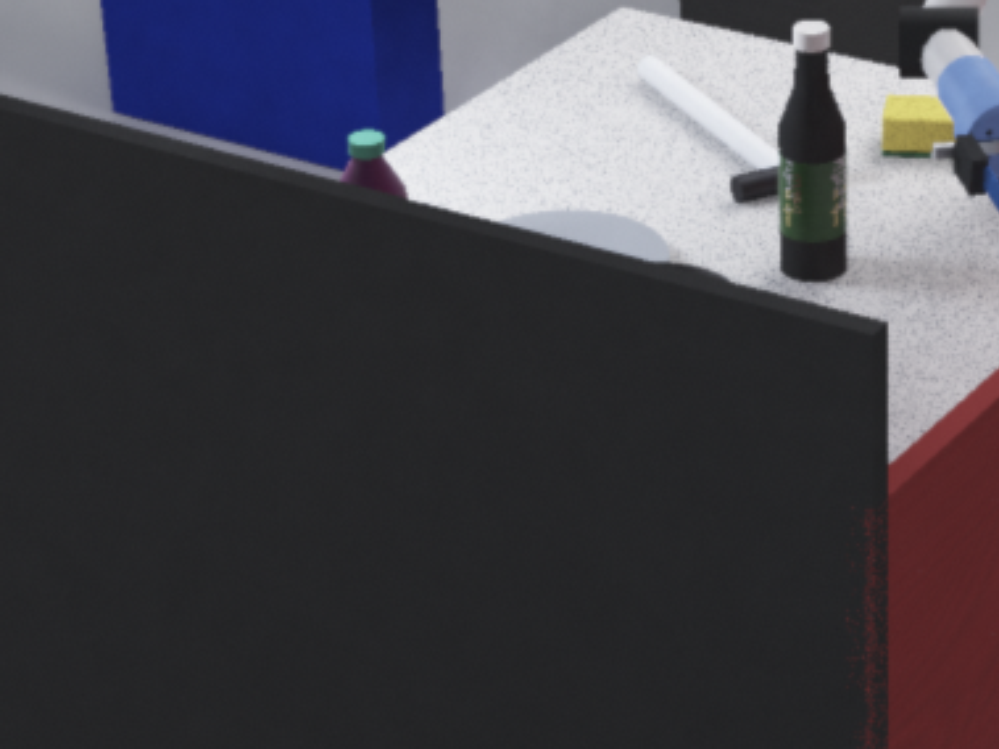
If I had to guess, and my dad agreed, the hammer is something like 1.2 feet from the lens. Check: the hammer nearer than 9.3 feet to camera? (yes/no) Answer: No.
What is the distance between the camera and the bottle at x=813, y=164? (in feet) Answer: 10.3 feet.
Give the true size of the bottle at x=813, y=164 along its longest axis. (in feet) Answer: 0.8 feet.
